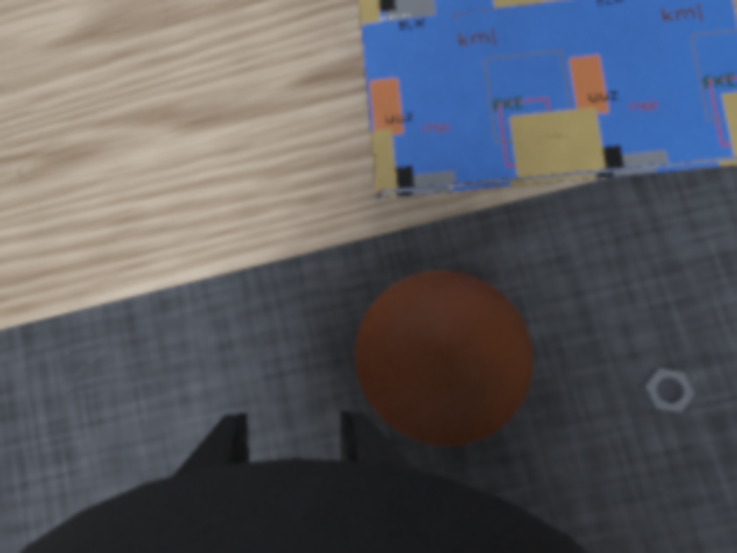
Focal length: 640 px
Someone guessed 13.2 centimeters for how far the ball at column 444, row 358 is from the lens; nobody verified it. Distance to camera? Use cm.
about 22.3 centimeters

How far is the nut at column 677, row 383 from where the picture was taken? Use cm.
about 28.4 centimeters

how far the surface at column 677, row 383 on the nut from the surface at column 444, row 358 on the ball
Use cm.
about 11.8 centimeters

